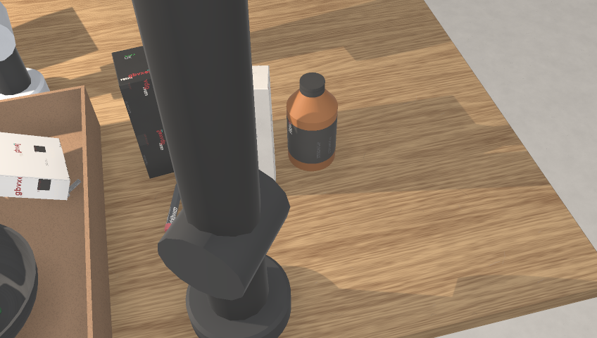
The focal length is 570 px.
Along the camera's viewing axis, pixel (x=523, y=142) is 190.1 cm out.
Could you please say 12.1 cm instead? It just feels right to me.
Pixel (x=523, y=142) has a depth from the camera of 190.1 cm.
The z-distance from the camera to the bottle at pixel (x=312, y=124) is 67.6 cm.
